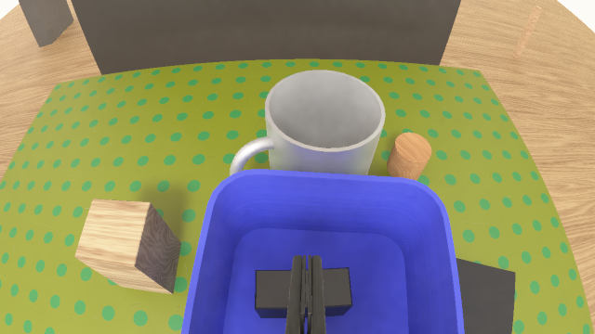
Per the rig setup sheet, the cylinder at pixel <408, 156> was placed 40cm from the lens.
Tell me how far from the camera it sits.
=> 40cm.
